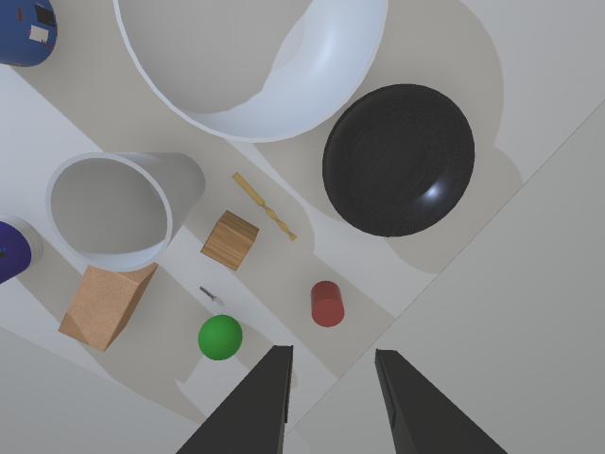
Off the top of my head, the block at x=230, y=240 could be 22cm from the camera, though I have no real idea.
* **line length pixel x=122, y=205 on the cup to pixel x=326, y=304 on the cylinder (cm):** 19
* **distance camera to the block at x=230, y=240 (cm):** 27
